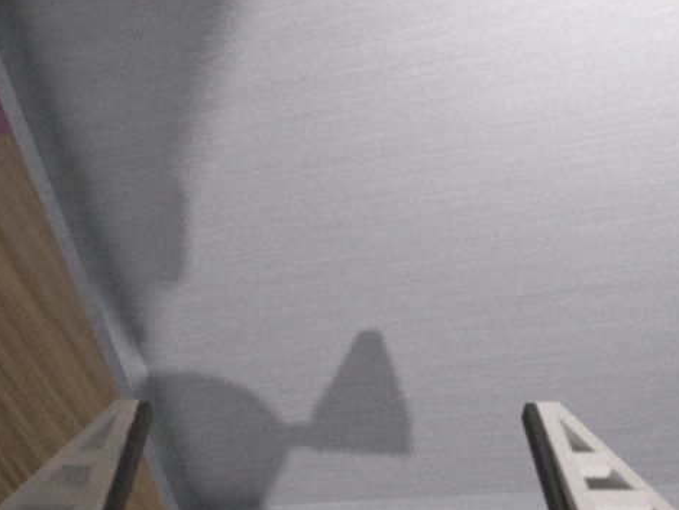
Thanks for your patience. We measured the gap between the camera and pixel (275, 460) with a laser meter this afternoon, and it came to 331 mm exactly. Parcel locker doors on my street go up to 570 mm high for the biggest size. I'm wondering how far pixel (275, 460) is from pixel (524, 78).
228 mm.

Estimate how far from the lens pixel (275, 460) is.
331 mm.

